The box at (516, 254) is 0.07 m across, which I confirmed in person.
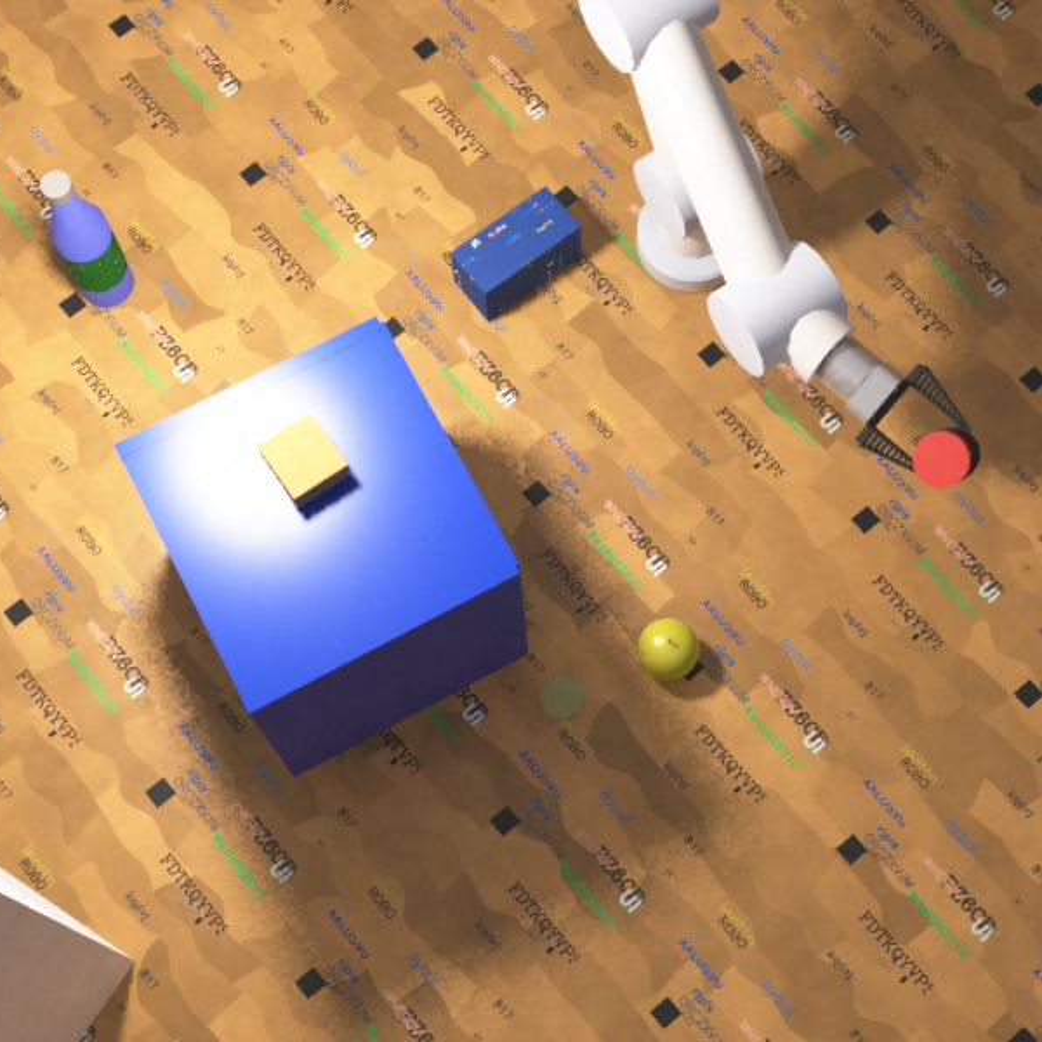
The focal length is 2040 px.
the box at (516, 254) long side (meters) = 0.12
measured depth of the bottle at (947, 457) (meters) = 1.57
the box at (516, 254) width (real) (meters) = 0.07
